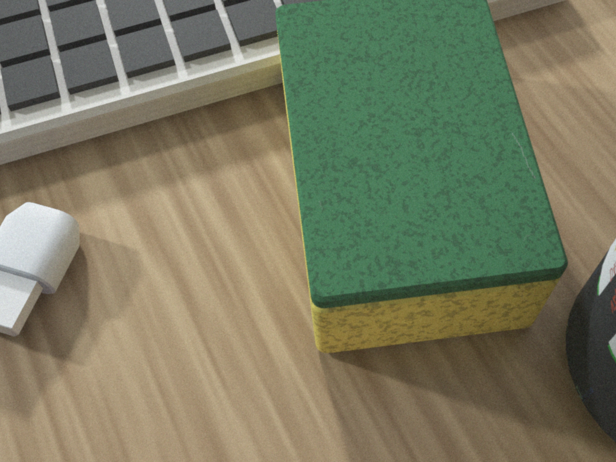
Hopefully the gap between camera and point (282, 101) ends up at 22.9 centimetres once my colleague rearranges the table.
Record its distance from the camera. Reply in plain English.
The distance between the lens and point (282, 101) is 25.6 centimetres.
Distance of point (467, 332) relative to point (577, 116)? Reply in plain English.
The Euclidean distance from point (577, 116) to point (467, 332) measures 8.9 centimetres.
